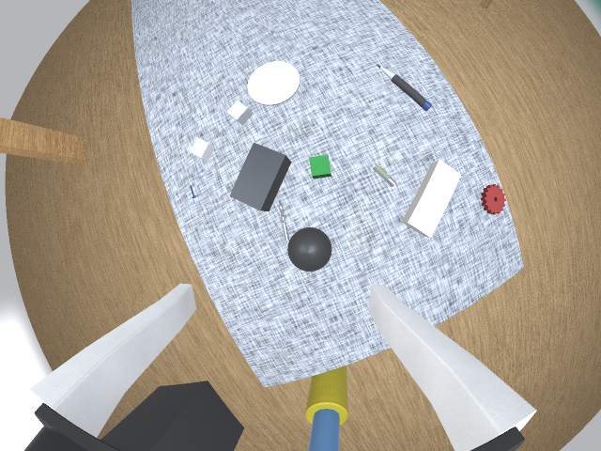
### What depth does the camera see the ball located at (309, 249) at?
The camera sees the ball located at (309, 249) at a depth of 12.7 inches.

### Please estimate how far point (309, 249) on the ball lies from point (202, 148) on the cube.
The direct distance between point (309, 249) on the ball and point (202, 148) on the cube works out to 10 inches.

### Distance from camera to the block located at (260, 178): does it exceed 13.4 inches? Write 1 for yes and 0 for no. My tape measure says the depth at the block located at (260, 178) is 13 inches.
0

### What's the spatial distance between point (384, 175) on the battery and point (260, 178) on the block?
Taking depth into account, point (384, 175) on the battery and point (260, 178) on the block are 7.3 inches apart.

